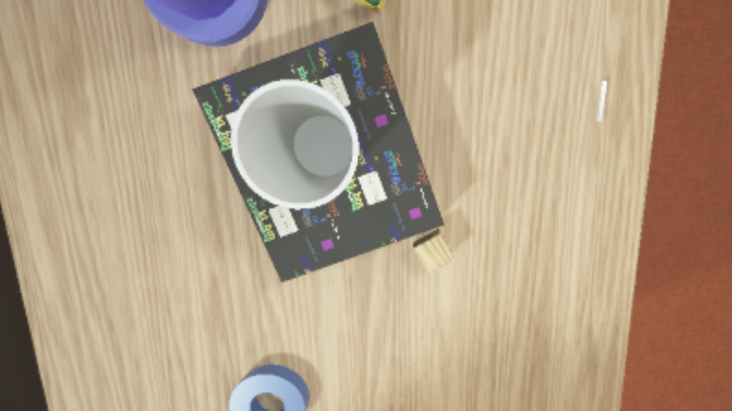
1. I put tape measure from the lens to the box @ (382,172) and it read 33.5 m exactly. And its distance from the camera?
33.5 m can't be right. It looks like about 33.5 centimeters.
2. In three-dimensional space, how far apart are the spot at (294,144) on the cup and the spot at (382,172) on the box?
Approx. 6.7 centimeters.
